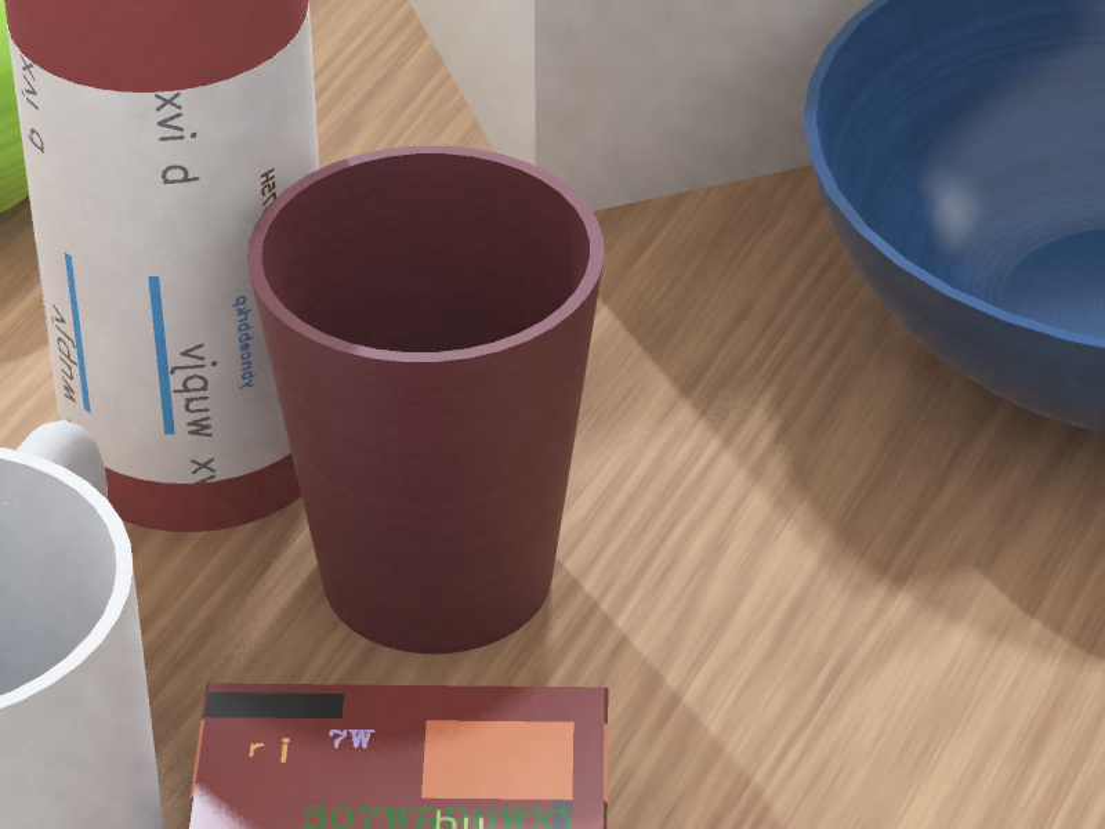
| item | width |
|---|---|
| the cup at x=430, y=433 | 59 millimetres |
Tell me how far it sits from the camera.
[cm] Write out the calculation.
True span ≈ 5.9 cm (your figure)
Edges: (287, 432), (586, 362)
Span in pixels = √((586 − 287)² + (432 − 362)²) = 307 px
Focal length ≈ 3260 px
Depth = focal length × true span / span in pixels = 3260 × 5.9 / 307 = 62.7 cm
